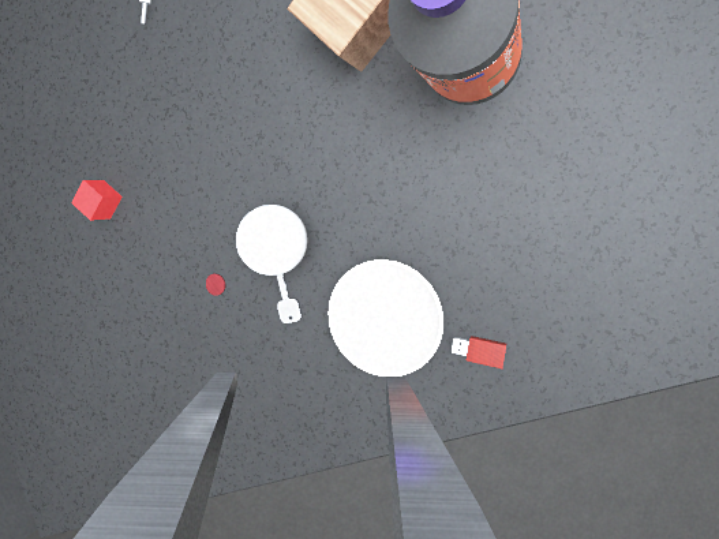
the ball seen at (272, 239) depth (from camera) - 39 cm
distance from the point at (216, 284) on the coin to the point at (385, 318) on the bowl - 16 cm
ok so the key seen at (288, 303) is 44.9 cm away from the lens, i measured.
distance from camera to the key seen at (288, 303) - 44.9 cm
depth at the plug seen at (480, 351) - 39.9 cm
